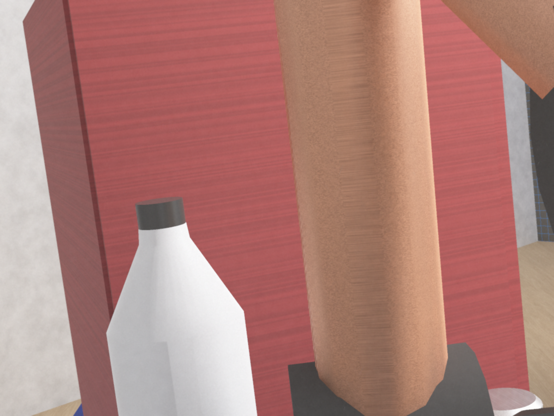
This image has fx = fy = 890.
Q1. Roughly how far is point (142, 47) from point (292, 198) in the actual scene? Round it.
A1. Approx. 6 inches.

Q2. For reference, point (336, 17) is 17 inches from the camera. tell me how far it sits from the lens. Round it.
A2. 17 inches.

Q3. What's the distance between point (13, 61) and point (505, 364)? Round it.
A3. Approx. 102 inches.

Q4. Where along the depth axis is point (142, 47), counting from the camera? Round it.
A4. Approx. 24 inches.

